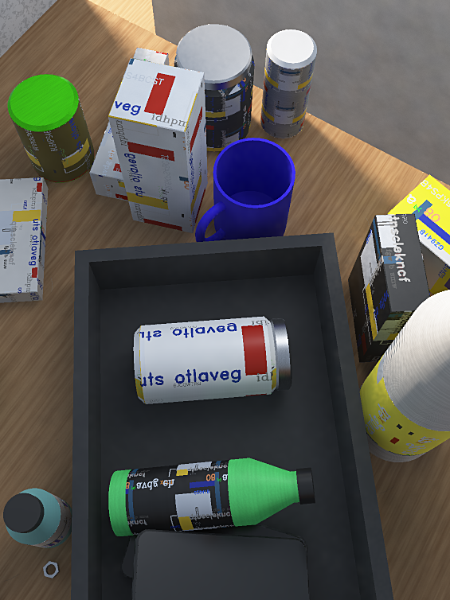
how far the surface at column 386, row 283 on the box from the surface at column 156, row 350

About 21.8 centimeters.

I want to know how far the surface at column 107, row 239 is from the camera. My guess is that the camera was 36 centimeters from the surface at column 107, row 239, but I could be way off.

About 78.1 centimeters.

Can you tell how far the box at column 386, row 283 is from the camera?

About 60.1 centimeters.

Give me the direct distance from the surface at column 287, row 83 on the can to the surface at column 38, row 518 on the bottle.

About 48.7 centimeters.

